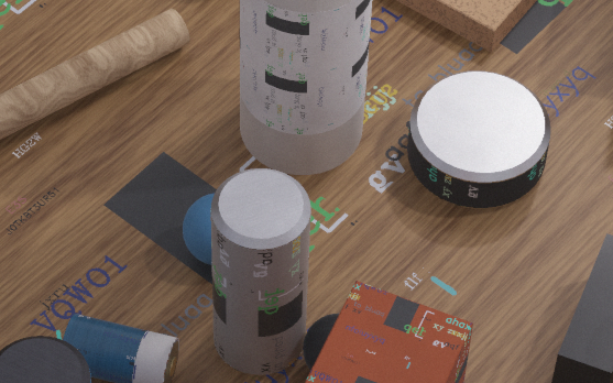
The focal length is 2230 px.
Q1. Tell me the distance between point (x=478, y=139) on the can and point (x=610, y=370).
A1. Around 18 cm

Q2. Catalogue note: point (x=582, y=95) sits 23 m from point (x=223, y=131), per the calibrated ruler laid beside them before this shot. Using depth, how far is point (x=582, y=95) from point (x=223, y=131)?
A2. Roughly 23 cm. The 23 m figure must have the wrong number or unit.

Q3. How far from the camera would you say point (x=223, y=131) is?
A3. Around 138 cm

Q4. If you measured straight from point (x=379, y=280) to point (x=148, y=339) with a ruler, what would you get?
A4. Around 15 cm

